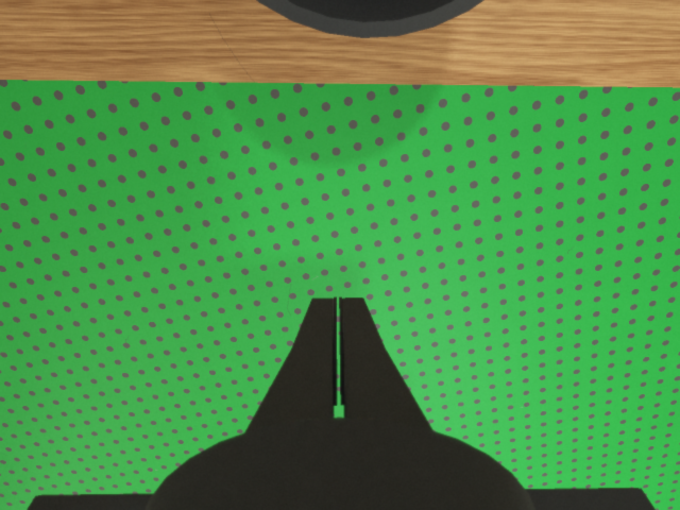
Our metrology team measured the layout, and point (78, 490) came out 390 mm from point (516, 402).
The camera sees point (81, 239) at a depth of 280 mm.
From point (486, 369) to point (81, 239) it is 300 mm.
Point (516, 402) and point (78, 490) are 390 mm apart.
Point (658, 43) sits 233 mm from the camera.
